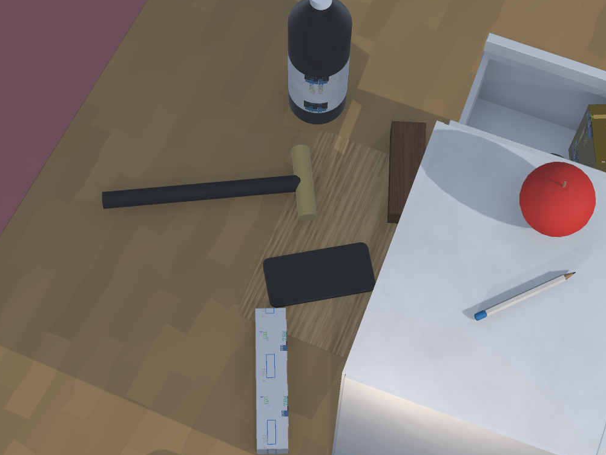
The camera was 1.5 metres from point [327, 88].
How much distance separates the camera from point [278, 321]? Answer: 1.5 metres
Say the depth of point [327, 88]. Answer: 1.5 metres
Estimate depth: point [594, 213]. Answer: 1.1 metres
